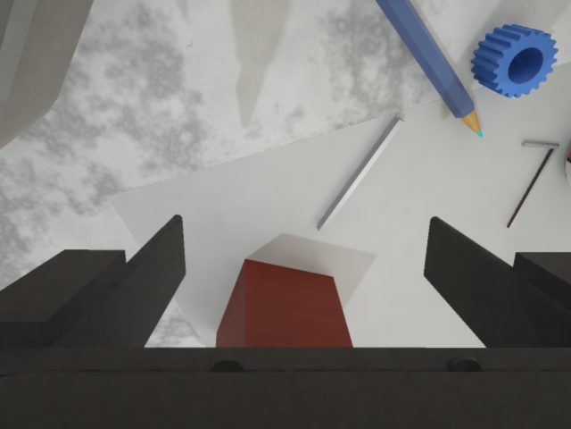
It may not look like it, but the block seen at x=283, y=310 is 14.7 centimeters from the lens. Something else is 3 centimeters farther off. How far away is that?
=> 17.7 centimeters
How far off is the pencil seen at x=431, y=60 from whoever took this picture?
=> 11.6 centimeters
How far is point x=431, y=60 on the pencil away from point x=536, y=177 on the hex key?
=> 7.6 centimeters
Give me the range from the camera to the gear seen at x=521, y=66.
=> 12.2 centimeters
